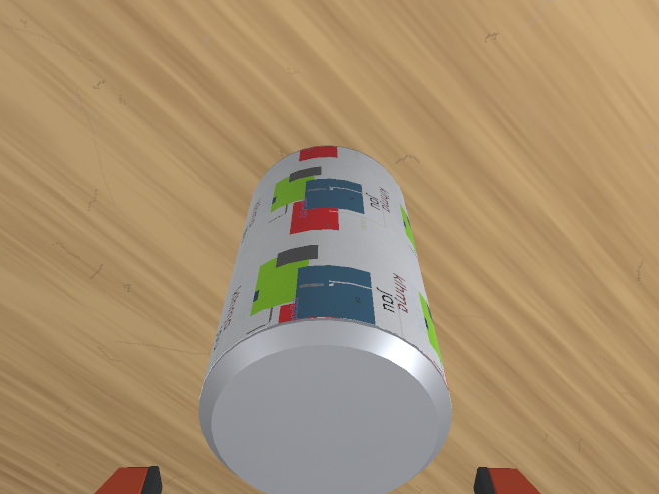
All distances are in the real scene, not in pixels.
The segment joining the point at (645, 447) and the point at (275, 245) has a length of 26.7 cm.
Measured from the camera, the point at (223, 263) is 27.3 cm away.
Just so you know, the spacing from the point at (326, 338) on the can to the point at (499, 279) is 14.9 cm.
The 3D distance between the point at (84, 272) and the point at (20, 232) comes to 3 cm.
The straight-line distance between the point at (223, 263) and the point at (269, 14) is 10.4 cm.
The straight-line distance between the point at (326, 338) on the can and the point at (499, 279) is 14.9 cm.
